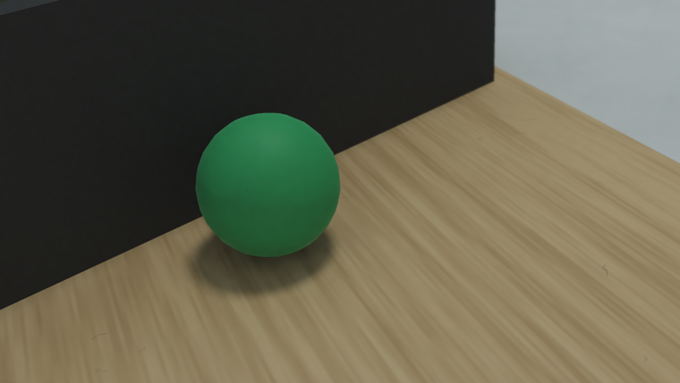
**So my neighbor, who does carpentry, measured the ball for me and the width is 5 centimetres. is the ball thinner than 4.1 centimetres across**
Nope

